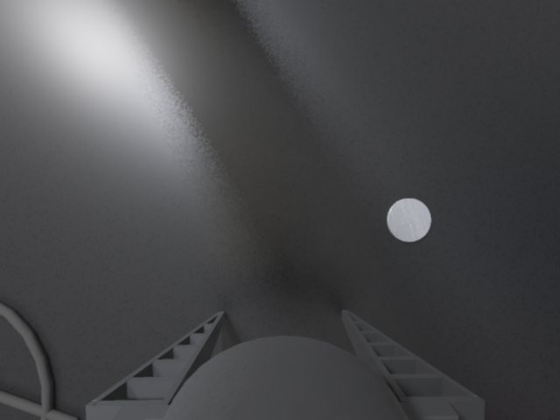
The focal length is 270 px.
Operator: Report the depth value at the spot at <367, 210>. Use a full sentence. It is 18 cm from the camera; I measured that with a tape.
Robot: The camera sees the spot at <367, 210> at a depth of 18 cm.
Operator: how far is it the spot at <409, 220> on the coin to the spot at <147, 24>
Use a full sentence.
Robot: The vector from the spot at <409, 220> on the coin to the spot at <147, 24> has a length of 21.1 cm.
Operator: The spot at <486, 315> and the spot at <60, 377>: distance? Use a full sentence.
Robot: The segment joining the spot at <486, 315> and the spot at <60, 377> has a length of 28 cm.
